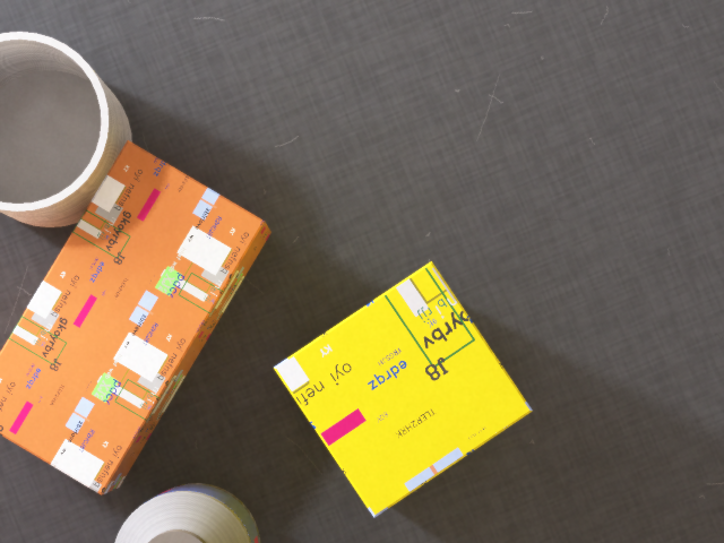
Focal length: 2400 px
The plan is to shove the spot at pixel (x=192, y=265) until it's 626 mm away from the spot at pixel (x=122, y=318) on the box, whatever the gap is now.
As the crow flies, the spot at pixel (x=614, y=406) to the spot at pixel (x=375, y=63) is 185 mm.
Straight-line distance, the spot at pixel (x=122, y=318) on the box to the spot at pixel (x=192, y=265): 36 mm.
